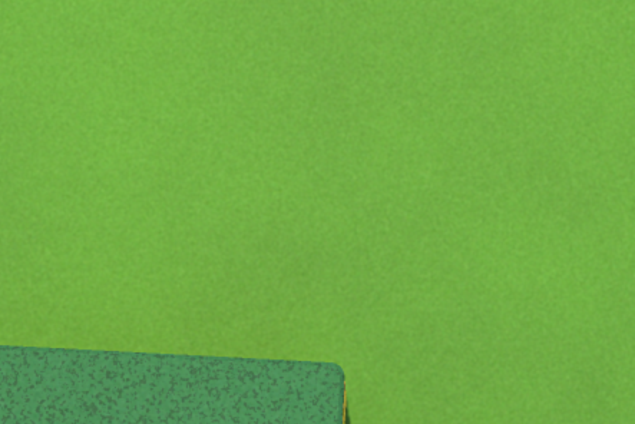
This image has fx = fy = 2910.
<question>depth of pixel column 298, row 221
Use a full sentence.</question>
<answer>The depth of pixel column 298, row 221 is 644 mm.</answer>
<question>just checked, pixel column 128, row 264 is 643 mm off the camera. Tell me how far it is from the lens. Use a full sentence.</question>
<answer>Along the camera's viewing axis, pixel column 128, row 264 is 643 mm out.</answer>
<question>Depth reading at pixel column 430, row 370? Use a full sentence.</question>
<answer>The z-distance from the camera to pixel column 430, row 370 is 637 mm.</answer>
